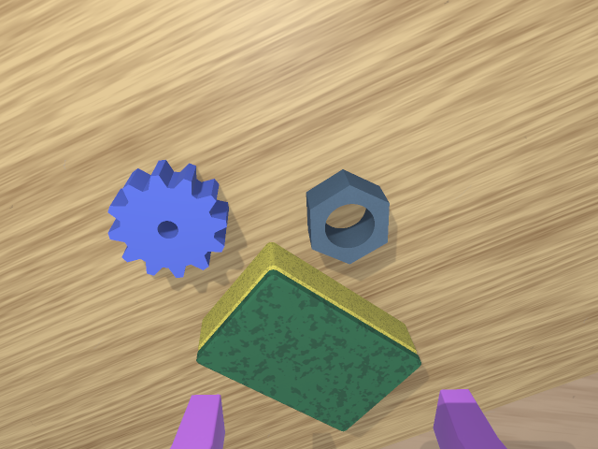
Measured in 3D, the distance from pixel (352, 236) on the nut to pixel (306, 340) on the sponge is 5 cm.
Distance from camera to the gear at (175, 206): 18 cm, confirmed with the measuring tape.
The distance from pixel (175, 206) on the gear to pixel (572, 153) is 17 cm.
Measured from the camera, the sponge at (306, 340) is 20 cm away.
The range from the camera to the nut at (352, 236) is 20 cm.
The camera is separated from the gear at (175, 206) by 18 cm.
